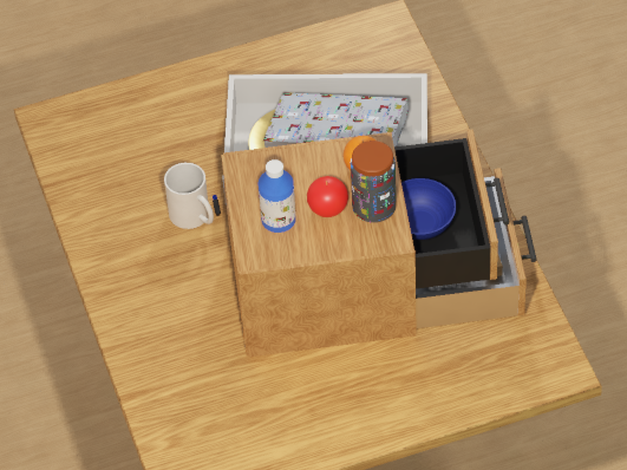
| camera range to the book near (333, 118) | 476 centimetres. |
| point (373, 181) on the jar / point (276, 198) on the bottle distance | 17 centimetres. |
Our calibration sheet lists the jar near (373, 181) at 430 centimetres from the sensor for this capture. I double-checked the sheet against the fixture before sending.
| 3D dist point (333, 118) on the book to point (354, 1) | 139 centimetres. |
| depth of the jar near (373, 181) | 430 centimetres. |
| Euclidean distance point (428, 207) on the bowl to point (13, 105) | 168 centimetres. |
